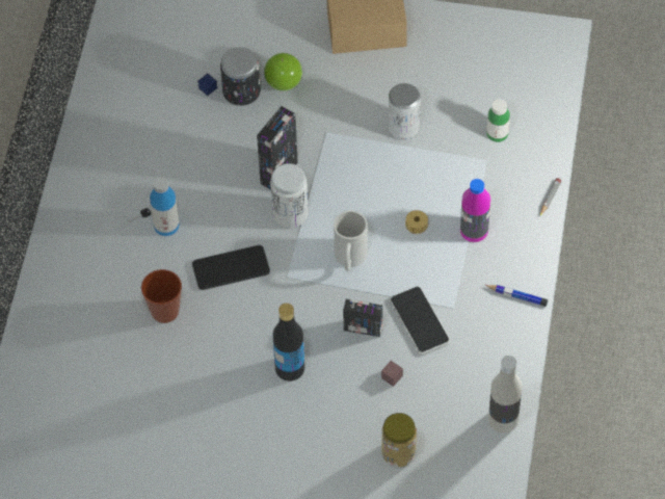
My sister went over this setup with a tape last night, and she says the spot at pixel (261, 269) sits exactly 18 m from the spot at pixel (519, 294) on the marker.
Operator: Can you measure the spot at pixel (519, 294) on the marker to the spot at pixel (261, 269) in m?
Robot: About 0.5 m, going by the photo. Is 18 m a typo?
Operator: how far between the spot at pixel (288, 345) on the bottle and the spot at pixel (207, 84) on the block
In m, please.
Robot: 0.7 m
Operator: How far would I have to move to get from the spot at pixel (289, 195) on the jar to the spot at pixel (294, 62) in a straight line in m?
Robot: 0.4 m
